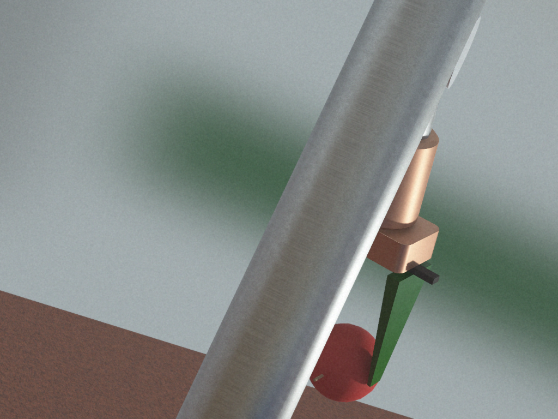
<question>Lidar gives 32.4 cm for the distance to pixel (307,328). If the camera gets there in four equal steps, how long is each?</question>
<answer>8.1 cm</answer>
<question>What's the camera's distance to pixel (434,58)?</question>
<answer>~32.9 cm</answer>
